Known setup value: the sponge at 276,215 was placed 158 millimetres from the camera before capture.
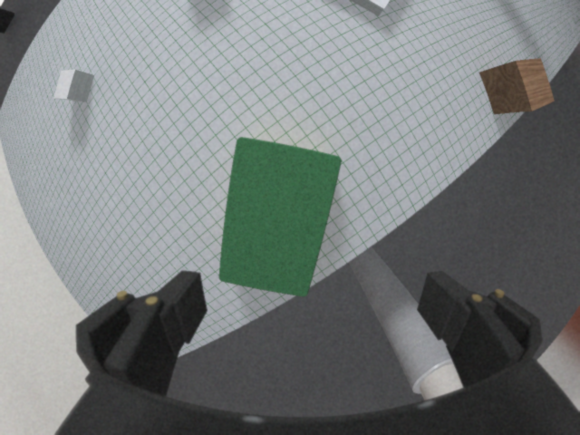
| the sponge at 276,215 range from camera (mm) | 158 |
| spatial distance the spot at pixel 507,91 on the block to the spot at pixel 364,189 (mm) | 193 |
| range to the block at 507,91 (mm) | 129 |
